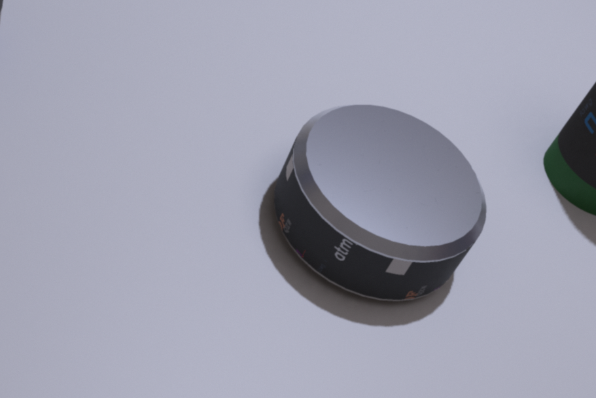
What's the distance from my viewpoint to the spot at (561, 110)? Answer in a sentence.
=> The depth is 52.7 cm.
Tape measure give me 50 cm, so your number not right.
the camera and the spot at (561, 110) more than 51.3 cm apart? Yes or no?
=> No
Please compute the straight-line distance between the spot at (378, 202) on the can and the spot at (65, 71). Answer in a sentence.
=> I get 14.3 cm.
